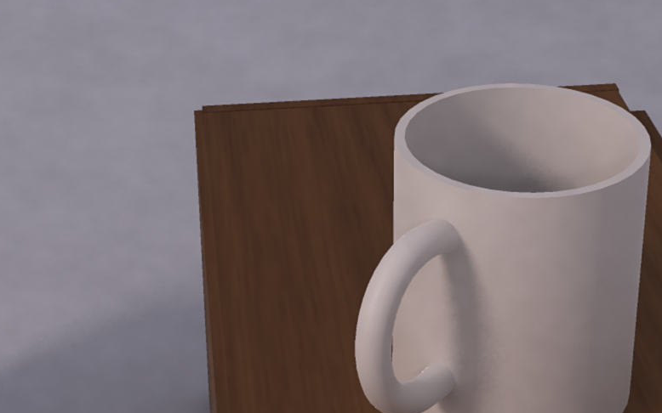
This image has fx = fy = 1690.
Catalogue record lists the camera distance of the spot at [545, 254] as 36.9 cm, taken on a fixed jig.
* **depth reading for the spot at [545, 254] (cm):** 36.9
